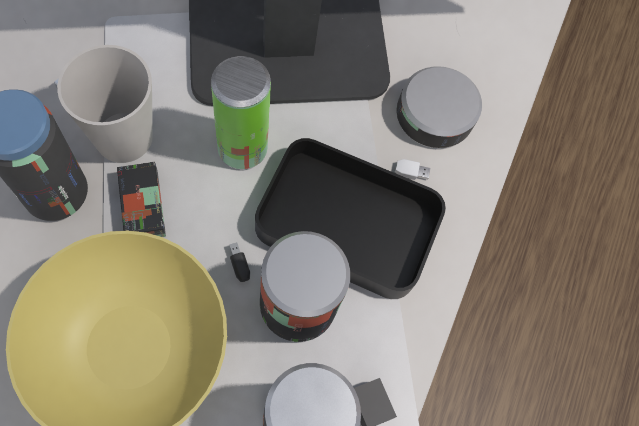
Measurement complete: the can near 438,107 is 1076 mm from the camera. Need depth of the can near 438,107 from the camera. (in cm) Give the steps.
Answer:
Depth = 107.6 cm (from the question)
So the depth is 107.6 cm.
